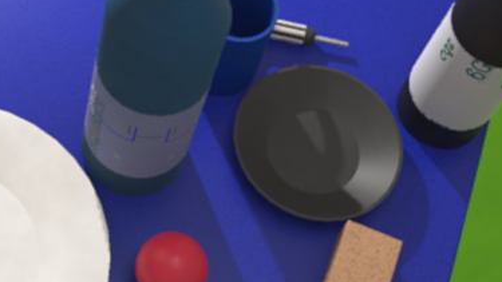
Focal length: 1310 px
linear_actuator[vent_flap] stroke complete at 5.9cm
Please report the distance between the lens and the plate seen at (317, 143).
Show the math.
Real size ≈ 14.1 cm
Endpoints: (241, 104), (395, 181)
Size in the image = √((395 − 241)² + (181 − 104)²) = 172 px
Distance = focal length × real size / size in the image = 1310 × 14.1 / 172 = 107.4 cm
